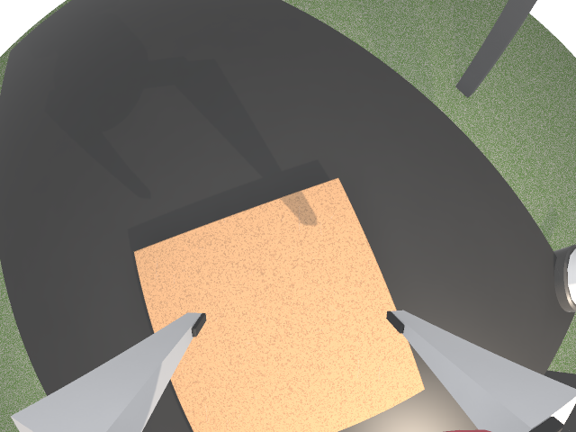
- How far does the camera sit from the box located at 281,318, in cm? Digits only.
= 19.4
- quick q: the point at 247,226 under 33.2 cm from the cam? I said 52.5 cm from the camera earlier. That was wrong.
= yep
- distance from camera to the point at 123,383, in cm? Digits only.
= 6.3
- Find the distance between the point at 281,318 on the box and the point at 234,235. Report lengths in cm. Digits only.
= 7.5
